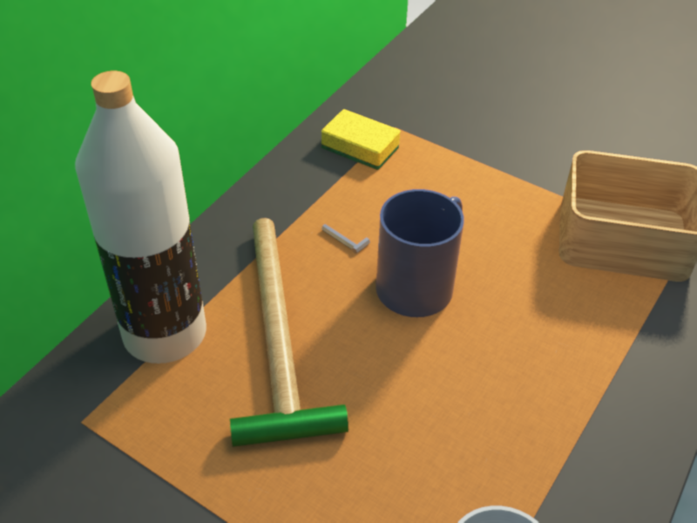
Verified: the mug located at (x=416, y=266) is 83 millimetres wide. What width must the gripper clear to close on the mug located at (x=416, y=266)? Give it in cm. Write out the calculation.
Physical span ≈ 8.3 cm (your figure)
There's nothing to calculate: the width is 8.3 cm.
